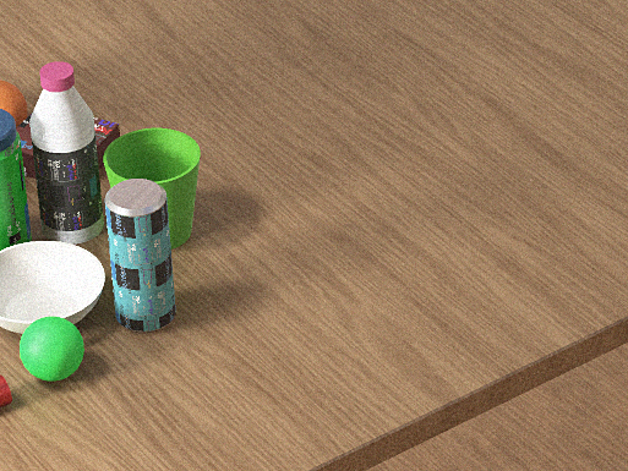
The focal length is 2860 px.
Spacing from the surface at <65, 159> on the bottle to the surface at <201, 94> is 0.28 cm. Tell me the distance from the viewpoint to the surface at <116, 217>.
approx. 2.42 m
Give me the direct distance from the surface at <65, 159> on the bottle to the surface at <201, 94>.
About 0.28 m, going by the photo. Is 0.28 cm a typo?
